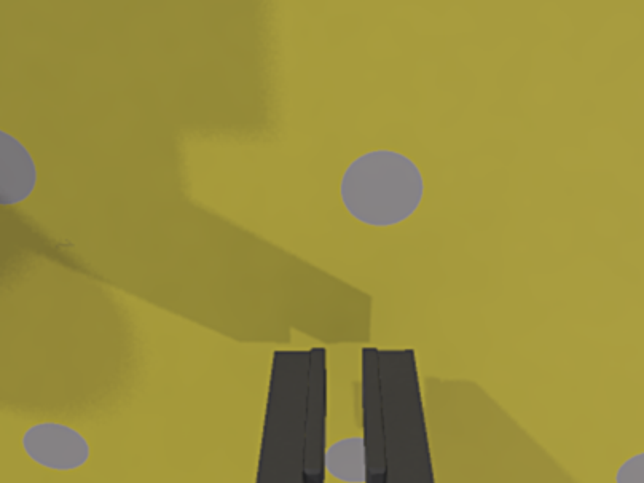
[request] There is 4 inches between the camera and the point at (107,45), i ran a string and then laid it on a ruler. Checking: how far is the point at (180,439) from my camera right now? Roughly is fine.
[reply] 5 inches
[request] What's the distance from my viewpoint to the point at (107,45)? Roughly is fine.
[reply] 4 inches
